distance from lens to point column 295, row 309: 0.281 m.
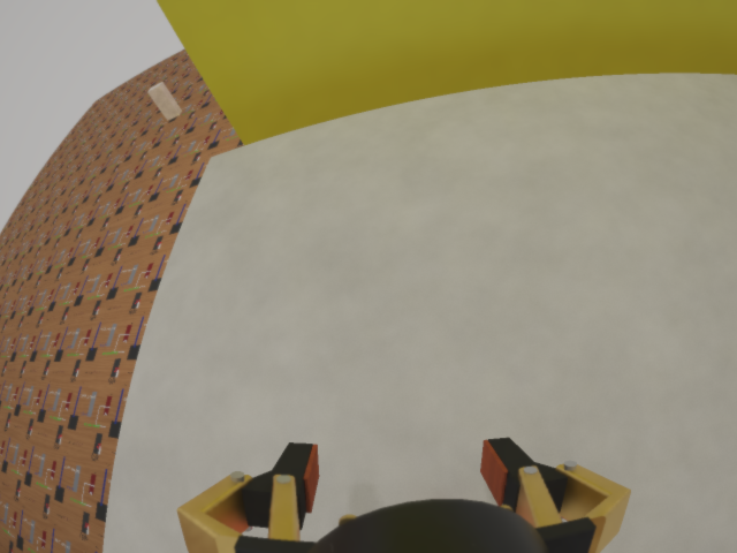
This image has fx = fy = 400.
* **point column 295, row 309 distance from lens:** 0.281 m
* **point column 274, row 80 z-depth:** 0.47 m
